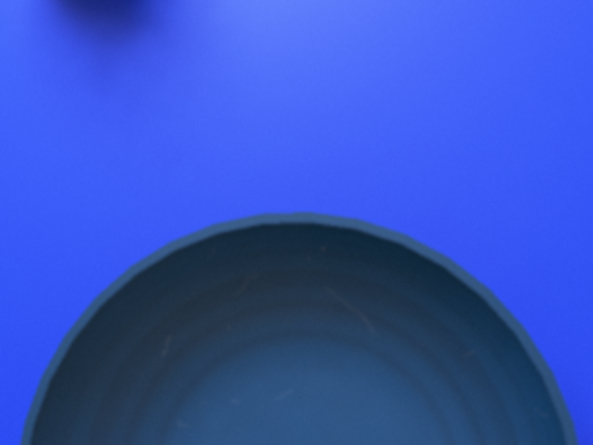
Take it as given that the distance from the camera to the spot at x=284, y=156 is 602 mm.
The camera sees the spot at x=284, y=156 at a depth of 602 mm.
